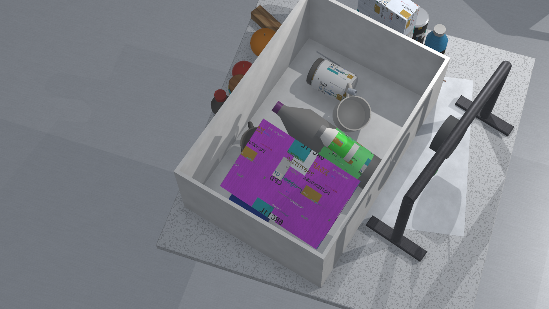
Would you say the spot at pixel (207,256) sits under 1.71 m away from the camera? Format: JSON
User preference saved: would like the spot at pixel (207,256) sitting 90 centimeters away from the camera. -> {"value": false}
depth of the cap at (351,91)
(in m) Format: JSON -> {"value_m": 2.15}
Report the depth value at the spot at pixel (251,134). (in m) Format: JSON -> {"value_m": 2.17}
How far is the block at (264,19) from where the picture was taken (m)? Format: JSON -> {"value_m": 2.37}
